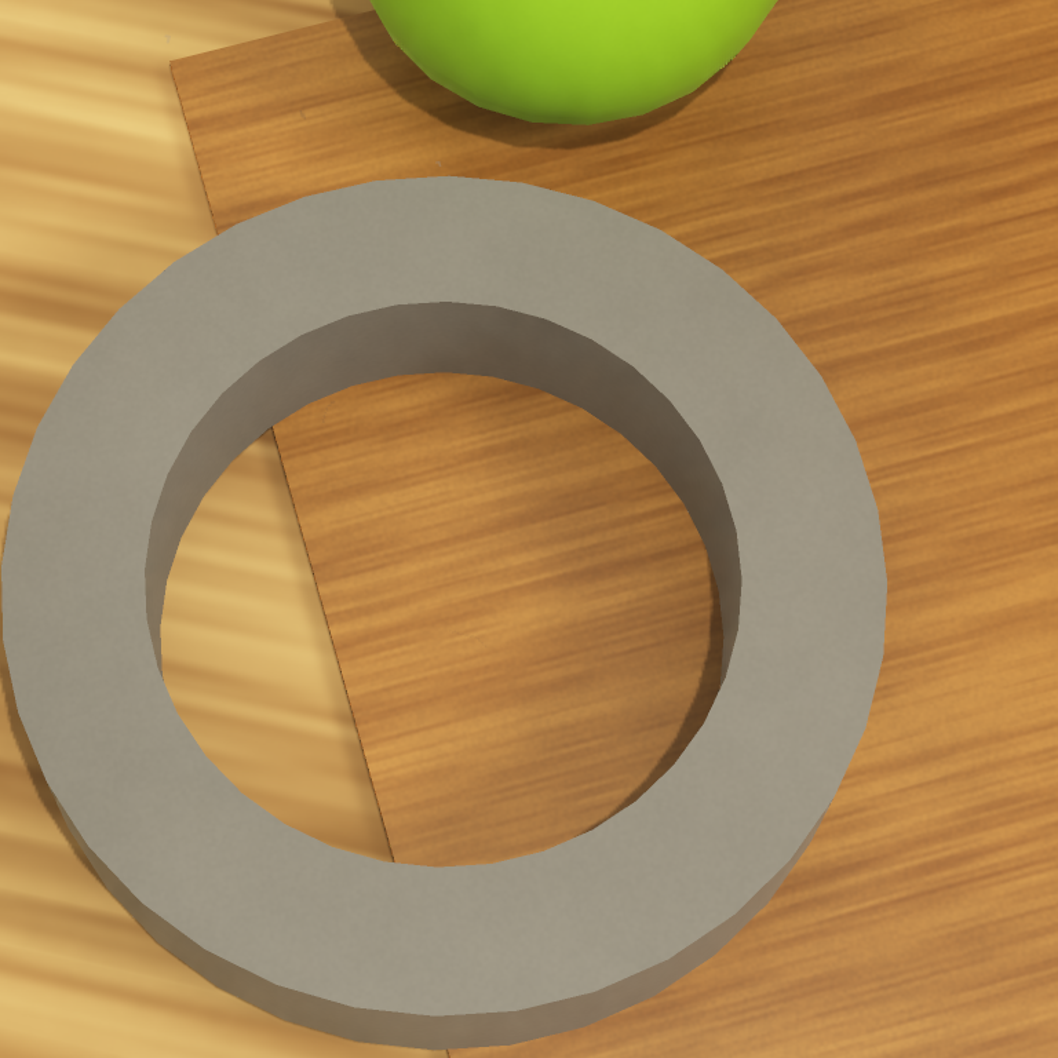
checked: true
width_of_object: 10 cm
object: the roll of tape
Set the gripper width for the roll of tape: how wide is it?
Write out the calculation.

Actual size ≈ 10.0 cm (as stated)
So the width is 10.0 cm.
